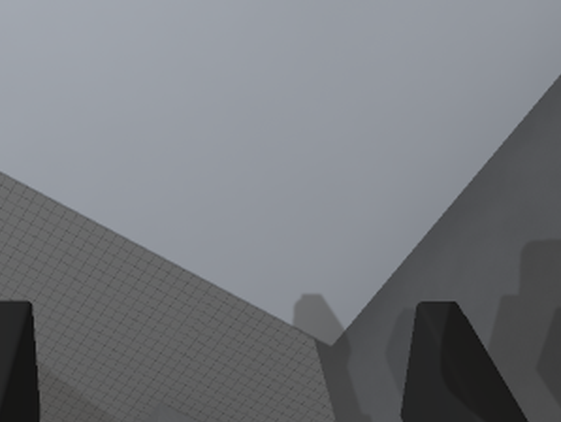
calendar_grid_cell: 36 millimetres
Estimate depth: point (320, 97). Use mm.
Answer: Approximately 388 millimetres.
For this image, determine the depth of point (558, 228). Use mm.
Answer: Approximately 351 millimetres.
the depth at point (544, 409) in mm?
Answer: Approximately 314 millimetres.
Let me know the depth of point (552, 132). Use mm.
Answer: Approximately 383 millimetres.
